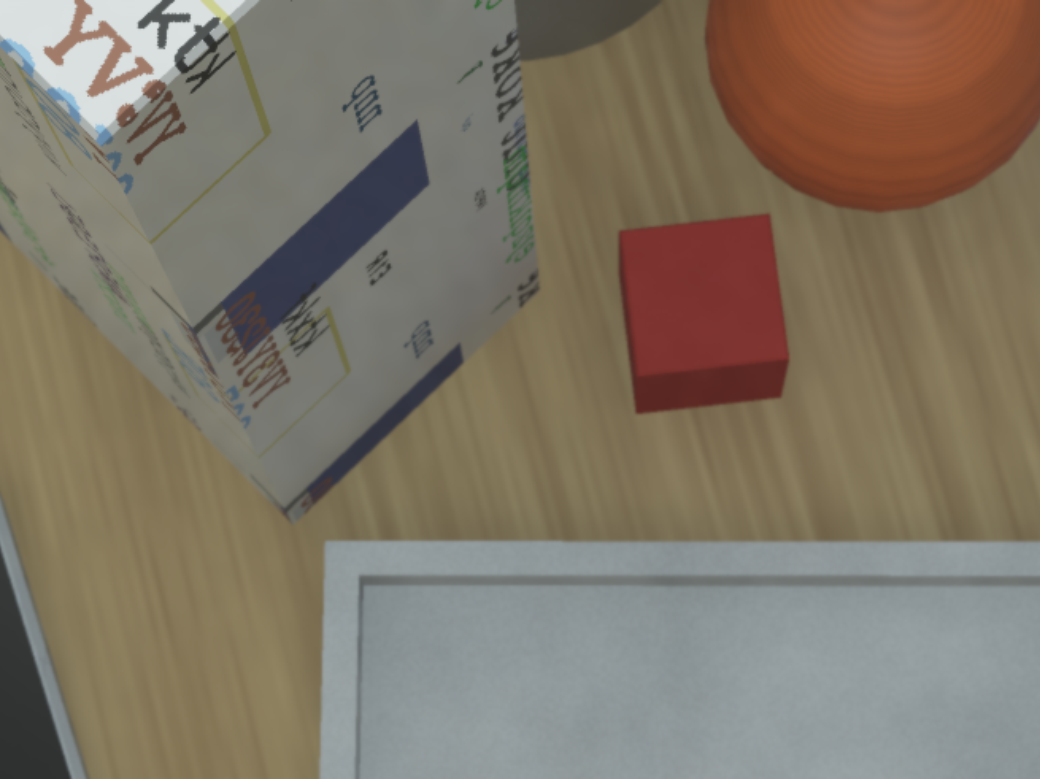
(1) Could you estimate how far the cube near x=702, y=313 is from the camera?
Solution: 0.476 metres
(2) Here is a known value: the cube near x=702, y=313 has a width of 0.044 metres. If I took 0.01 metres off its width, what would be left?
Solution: 0.034 metres
